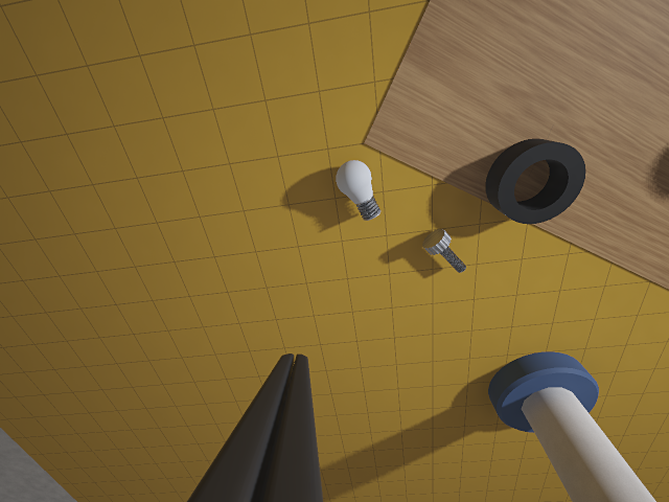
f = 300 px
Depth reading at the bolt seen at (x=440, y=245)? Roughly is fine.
21 centimetres
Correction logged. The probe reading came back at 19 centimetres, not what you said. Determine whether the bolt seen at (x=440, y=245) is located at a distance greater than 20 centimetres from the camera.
No
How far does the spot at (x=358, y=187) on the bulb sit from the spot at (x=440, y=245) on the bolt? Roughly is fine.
7 centimetres
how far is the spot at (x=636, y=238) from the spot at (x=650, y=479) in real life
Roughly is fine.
33 centimetres
